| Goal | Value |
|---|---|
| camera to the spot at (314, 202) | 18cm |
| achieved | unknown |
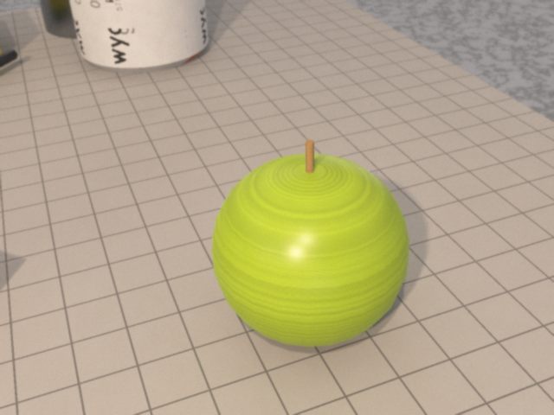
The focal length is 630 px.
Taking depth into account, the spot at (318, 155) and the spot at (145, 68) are 23.9cm apart.
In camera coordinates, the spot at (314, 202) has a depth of 18.2cm.
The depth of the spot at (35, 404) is 19.7cm.
